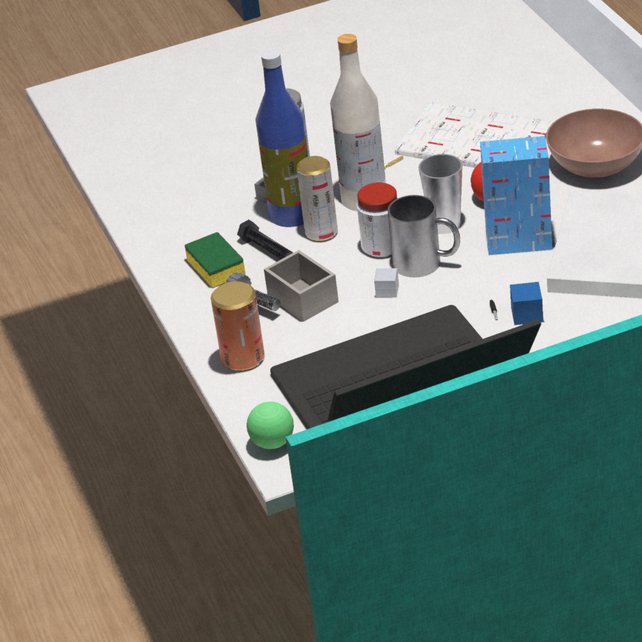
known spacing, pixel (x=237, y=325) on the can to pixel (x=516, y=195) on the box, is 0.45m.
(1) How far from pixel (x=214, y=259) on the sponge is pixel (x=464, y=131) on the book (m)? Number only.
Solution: 0.49
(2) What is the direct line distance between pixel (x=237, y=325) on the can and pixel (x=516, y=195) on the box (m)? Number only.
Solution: 0.45
